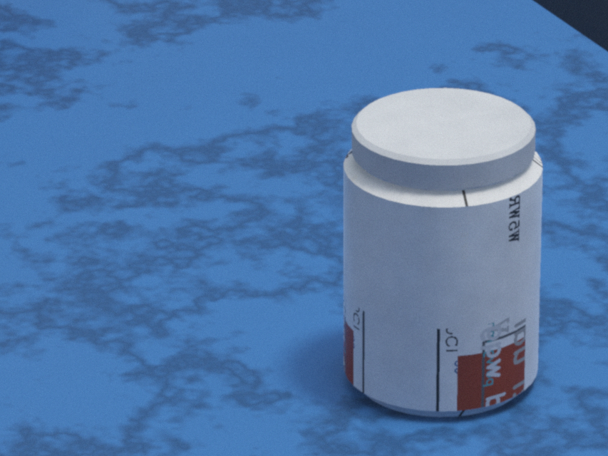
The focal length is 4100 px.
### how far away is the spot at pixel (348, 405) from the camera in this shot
1.8 metres.

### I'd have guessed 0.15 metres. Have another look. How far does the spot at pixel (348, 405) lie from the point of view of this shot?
1.8 metres.

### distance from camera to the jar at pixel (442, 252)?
1.75 metres.

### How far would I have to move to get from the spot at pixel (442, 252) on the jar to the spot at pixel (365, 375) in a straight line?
0.08 metres.

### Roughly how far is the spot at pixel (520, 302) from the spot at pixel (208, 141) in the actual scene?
0.32 metres.

